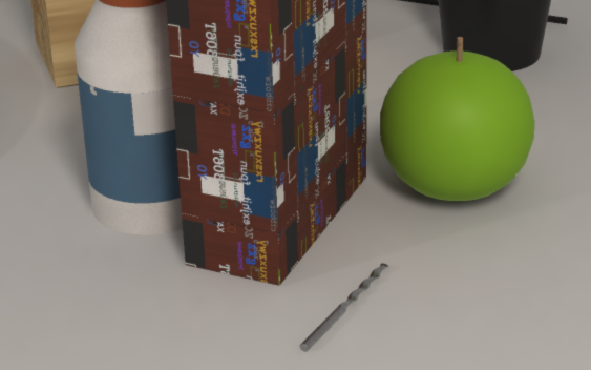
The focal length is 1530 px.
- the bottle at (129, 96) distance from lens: 24 inches
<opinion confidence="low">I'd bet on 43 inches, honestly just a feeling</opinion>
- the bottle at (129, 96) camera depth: 24 inches
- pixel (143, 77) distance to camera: 24 inches
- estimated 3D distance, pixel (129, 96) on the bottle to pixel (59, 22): 6 inches
